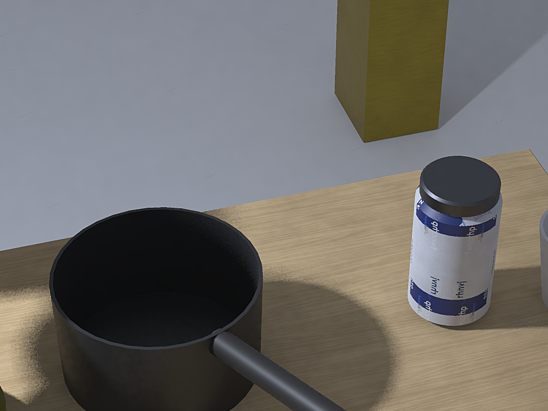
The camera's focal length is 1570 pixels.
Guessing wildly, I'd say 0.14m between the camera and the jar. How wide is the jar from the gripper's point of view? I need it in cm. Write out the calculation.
Depth ≈ 129.9 cm
Endpoints: (412, 235), (497, 246)
Span in the image = sqrt((497 - 412)^2 + (246 - 235)^2) = 86 px
Actual span = depth * span in the image / focal length = 129.9 * 86 / 1570 = 7.1 cm
